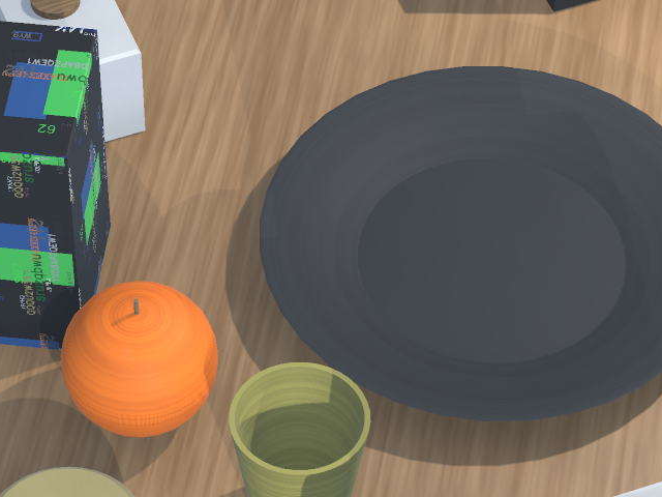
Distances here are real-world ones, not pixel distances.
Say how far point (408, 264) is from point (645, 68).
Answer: 0.22 m.
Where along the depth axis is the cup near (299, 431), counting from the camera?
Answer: 1.59 m.
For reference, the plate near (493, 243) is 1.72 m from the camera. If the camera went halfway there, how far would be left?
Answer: 0.86 m.
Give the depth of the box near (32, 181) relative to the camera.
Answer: 1.57 m.
